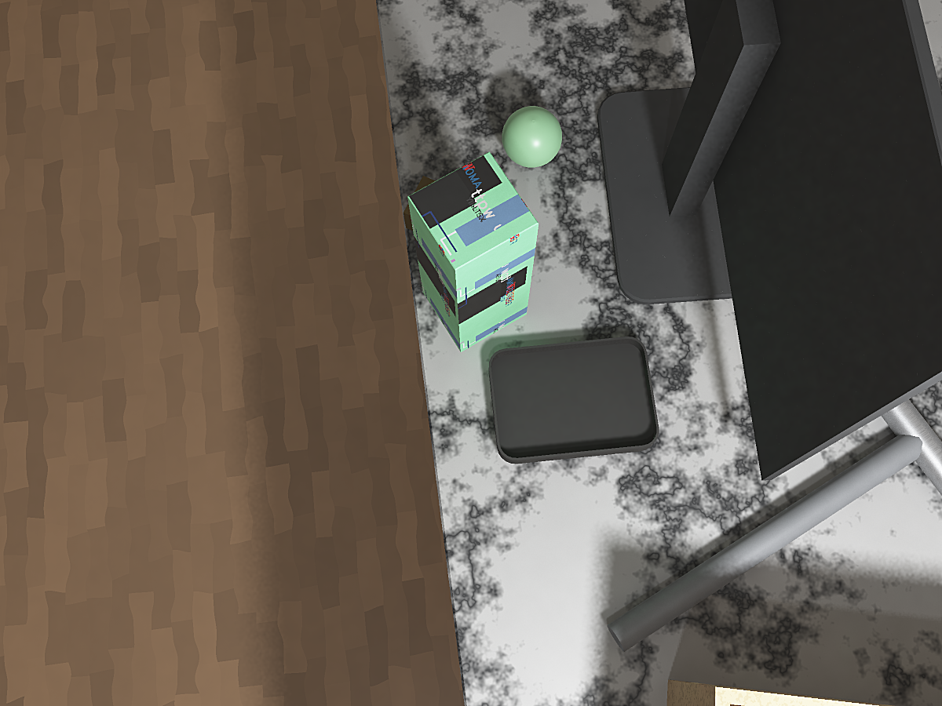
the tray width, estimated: 14.3 centimeters
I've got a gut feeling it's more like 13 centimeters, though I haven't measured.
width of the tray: 14.3 centimeters
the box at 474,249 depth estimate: 69.7 centimeters
